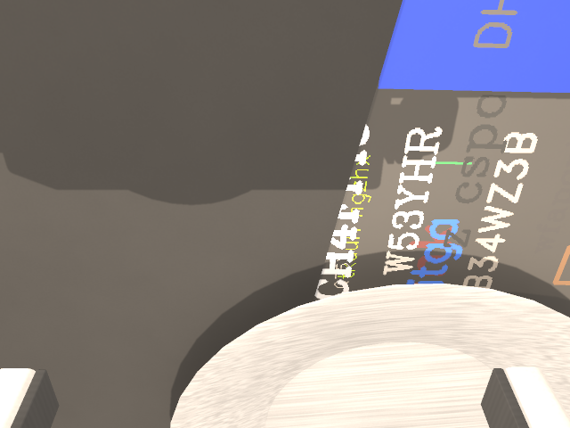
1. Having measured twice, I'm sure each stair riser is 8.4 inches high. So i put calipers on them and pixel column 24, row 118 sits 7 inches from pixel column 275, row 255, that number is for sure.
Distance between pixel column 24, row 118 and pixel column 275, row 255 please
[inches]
7 inches
